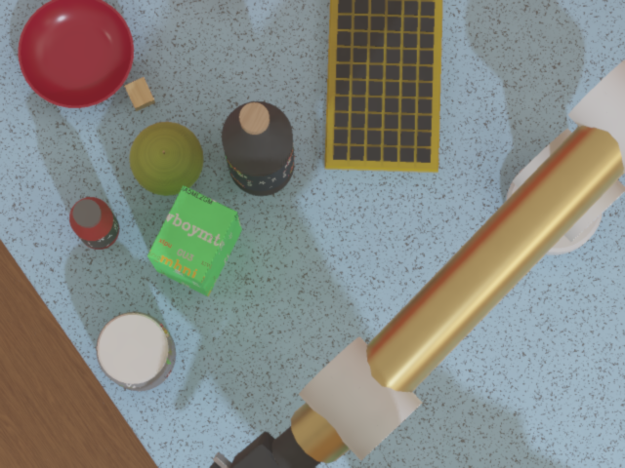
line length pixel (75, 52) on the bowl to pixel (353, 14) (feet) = 1
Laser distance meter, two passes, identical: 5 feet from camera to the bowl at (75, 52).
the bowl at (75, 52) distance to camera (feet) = 5
